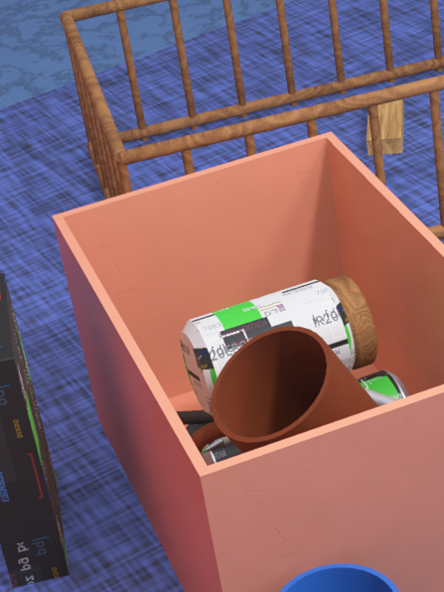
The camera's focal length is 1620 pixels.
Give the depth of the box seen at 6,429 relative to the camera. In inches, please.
37.6in
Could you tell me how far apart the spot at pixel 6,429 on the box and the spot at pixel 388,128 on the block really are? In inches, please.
23in
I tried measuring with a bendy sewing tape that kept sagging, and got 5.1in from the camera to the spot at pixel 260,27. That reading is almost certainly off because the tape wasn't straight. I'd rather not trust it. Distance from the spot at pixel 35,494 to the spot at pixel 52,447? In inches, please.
5.9in
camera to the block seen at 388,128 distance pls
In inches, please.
55.9in
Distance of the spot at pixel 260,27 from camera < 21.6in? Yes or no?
no
